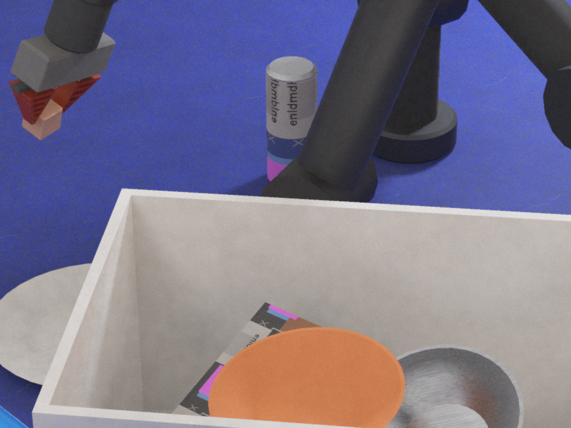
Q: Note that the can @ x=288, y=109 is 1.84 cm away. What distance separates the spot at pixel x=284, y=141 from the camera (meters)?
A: around 1.86 m
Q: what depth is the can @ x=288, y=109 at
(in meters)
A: It looks closer to 1.84 m, so I'd double-check that 1.84 cm.
